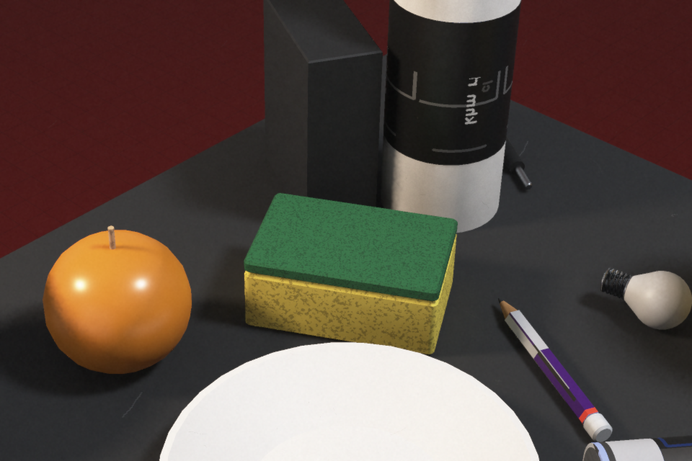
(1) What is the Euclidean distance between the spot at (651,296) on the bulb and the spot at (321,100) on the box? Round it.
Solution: Around 17 centimeters.
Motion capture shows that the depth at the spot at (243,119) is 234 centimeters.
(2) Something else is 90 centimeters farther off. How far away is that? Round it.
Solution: 324 centimeters.
